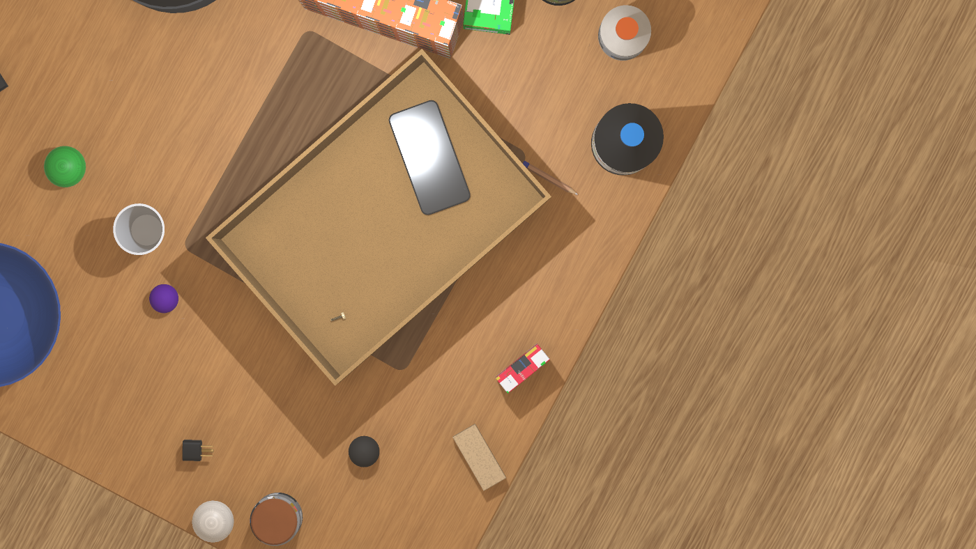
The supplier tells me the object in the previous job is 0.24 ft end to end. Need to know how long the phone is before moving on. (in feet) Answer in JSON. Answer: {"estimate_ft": 0.5}
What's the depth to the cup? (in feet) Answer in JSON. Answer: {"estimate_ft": 15.6}
